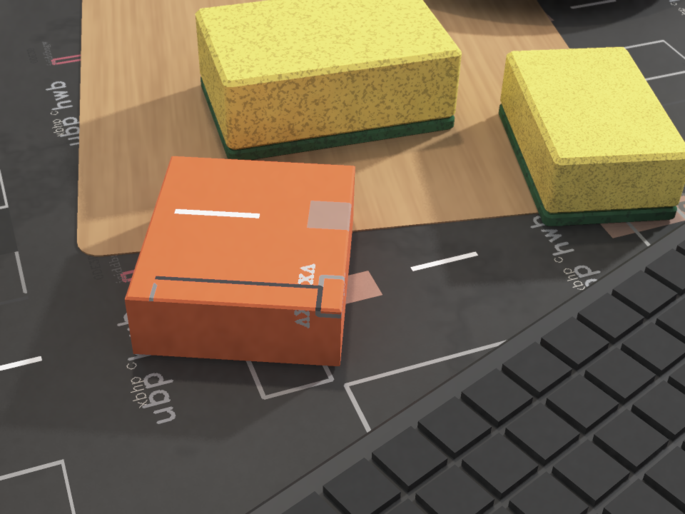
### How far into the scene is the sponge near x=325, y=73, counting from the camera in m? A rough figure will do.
0.43 m

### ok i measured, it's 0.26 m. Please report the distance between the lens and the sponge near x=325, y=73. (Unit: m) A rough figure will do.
0.26 m

